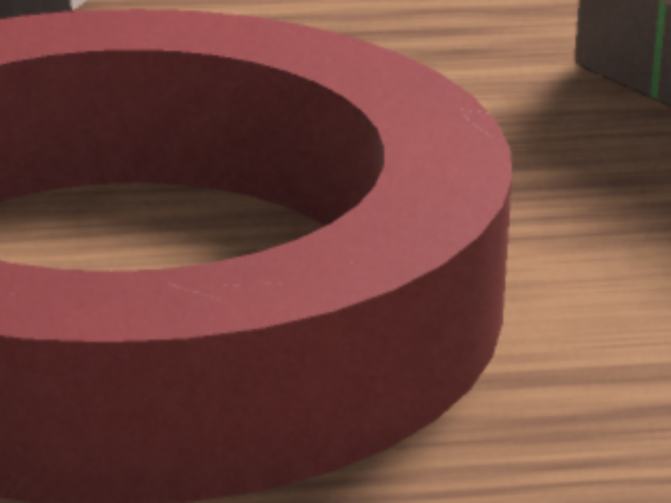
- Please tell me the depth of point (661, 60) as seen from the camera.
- approx. 38.1 cm
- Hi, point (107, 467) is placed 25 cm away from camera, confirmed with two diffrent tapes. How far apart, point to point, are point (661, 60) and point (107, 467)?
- approx. 14.9 cm
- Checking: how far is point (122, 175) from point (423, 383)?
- approx. 8.3 cm
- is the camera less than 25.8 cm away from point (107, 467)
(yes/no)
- yes
